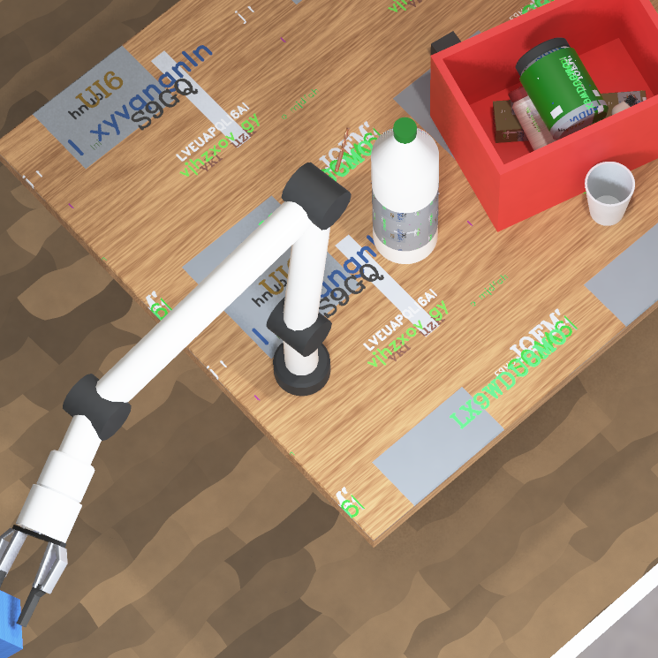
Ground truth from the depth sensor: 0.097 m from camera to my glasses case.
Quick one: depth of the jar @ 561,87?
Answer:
4.66 m
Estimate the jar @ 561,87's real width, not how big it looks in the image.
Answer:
0.08 m
